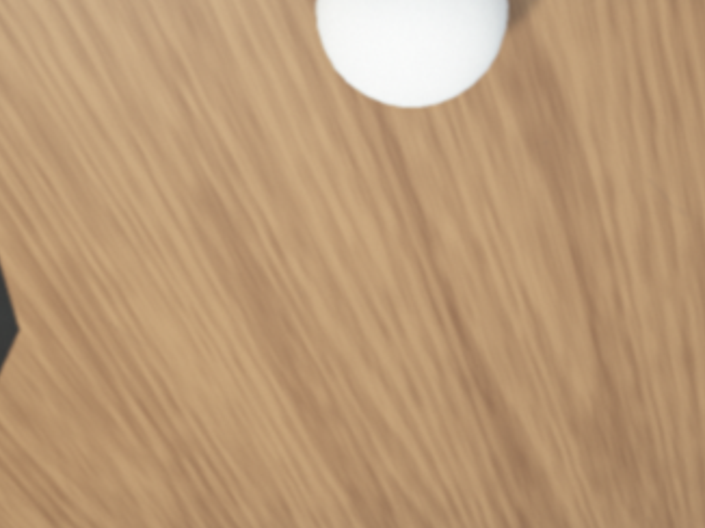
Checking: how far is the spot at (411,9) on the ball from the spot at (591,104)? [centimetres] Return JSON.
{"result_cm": 7.2}
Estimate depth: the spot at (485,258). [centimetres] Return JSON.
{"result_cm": 26.7}
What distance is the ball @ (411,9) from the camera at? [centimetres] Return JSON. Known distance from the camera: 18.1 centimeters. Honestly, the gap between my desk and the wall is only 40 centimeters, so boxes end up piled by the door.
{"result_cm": 18.1}
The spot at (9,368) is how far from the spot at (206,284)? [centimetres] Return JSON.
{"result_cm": 7.2}
